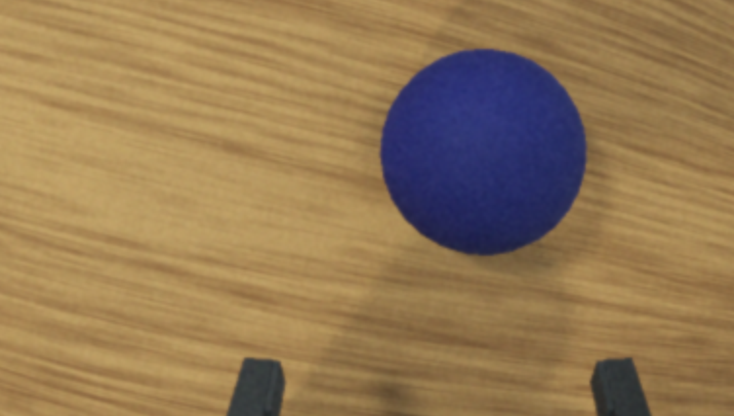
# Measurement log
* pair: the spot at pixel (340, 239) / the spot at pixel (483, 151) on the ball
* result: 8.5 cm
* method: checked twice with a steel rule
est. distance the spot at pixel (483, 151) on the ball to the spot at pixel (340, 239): 8.5 cm
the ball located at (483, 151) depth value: 18 cm
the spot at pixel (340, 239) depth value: 24.7 cm
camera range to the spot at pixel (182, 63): 23.6 cm
